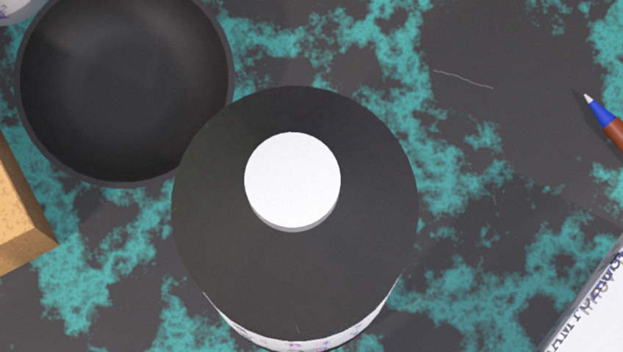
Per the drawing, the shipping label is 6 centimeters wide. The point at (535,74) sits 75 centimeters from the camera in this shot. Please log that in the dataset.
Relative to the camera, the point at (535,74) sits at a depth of 75 centimeters.
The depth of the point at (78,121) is 74 centimeters.
